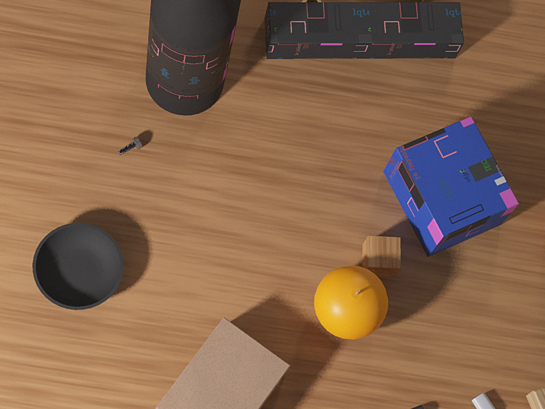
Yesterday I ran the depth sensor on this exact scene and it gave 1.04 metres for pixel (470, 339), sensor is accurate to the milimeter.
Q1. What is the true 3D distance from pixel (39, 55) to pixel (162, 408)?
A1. 0.29 metres

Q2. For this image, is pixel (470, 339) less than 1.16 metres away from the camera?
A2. yes

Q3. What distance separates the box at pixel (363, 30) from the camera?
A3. 1.08 metres

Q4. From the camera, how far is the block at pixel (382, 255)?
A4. 1.03 metres

